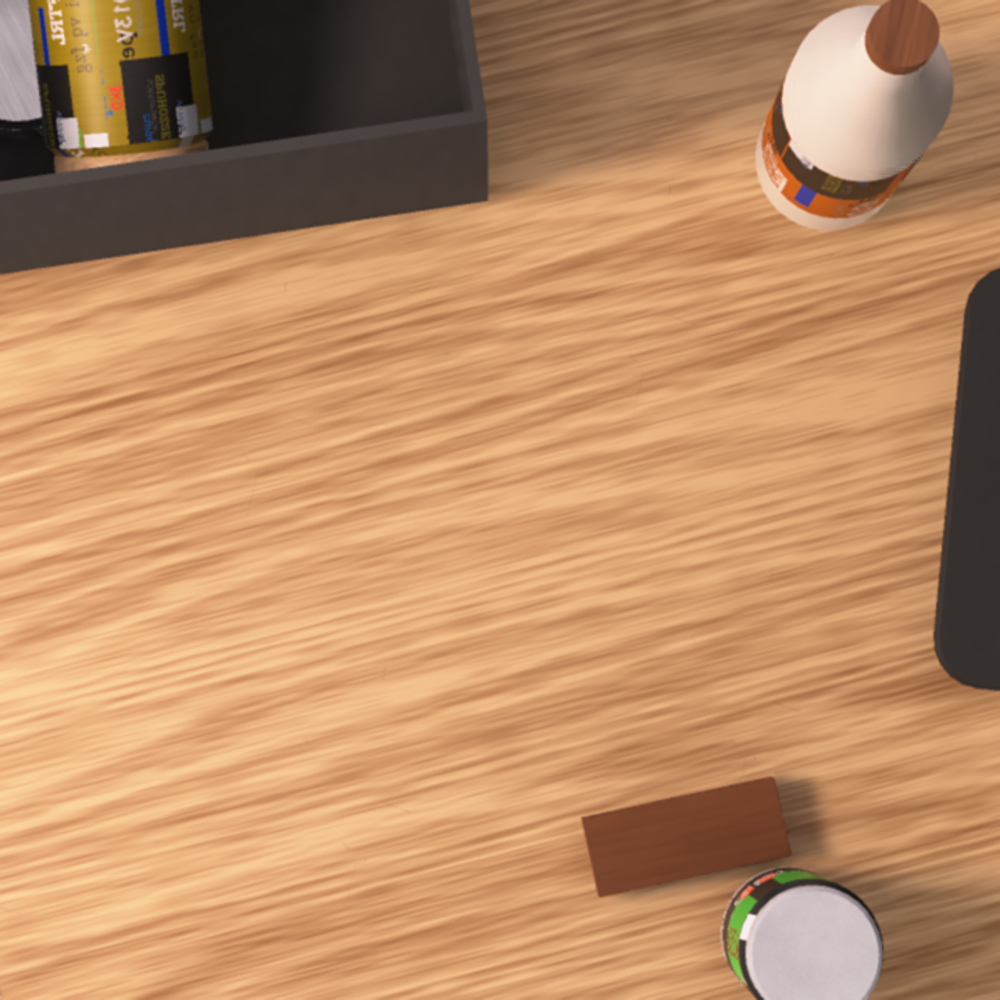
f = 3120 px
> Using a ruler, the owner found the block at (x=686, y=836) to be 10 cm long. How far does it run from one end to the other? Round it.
10 cm
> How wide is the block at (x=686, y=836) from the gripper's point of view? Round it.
about 4 cm
